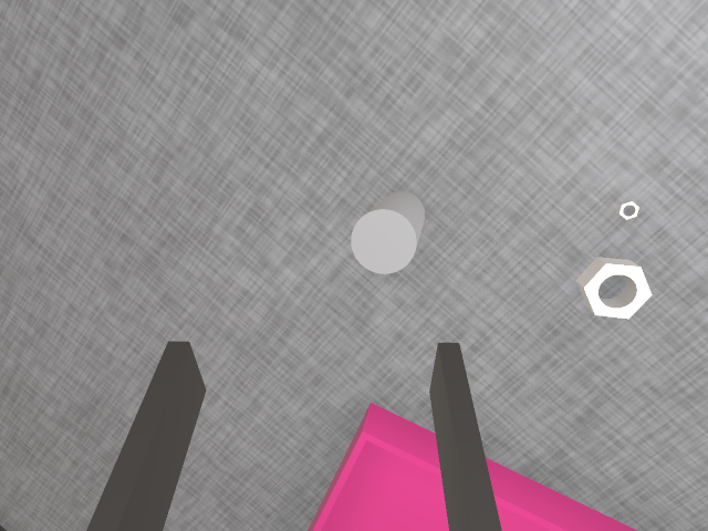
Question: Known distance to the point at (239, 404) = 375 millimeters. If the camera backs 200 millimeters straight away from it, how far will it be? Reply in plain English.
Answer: That would be 575 millimeters.

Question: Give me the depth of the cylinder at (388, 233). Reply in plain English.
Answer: The distance between the lens and the cylinder at (388, 233) is 219 millimeters.

